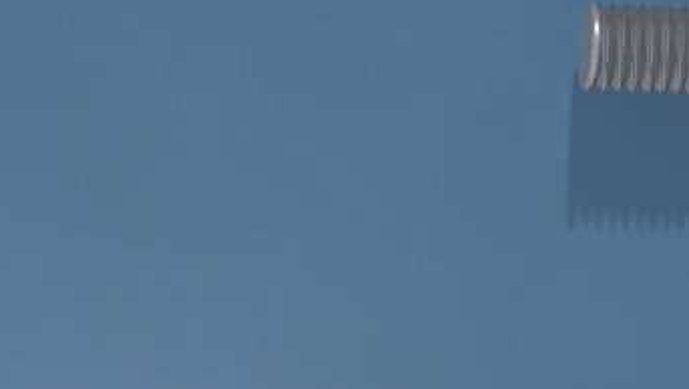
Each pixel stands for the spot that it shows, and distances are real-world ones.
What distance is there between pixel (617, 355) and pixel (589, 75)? 4.3 cm
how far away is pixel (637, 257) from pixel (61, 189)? 7.1 cm
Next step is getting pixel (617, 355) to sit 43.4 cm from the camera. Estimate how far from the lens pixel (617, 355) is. 17.9 cm
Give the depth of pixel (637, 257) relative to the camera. 17.5 cm
